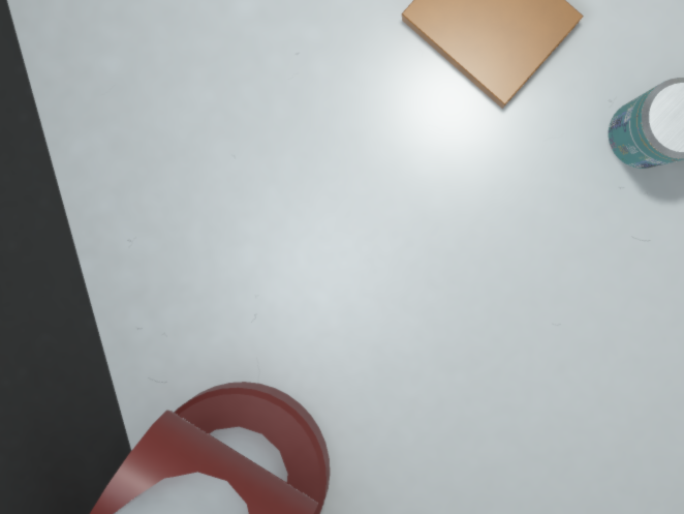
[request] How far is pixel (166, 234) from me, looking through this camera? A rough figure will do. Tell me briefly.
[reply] Roughly 81 cm from the viewpoint.
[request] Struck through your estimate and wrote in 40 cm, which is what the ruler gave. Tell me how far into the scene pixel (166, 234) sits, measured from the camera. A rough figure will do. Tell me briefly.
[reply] 40 cm.
